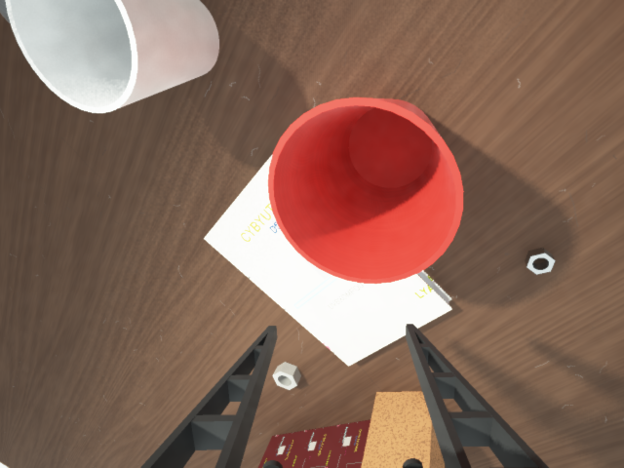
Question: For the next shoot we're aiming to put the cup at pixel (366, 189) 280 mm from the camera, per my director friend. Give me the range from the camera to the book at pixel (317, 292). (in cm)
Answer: Around 31.1 cm

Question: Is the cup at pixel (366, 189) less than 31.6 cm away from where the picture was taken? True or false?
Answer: True

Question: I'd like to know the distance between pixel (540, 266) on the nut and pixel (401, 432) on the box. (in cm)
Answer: Around 19.6 cm

